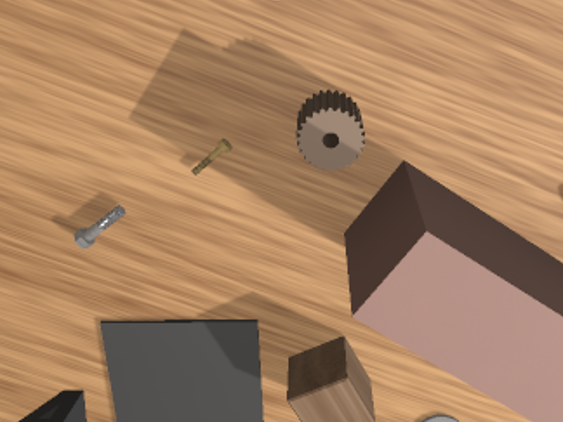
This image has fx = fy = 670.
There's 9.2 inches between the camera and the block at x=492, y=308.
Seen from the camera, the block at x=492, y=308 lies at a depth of 9.2 inches.
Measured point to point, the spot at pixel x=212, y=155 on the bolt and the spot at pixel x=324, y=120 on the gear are 2.1 inches apart.
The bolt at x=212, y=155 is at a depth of 10.6 inches.
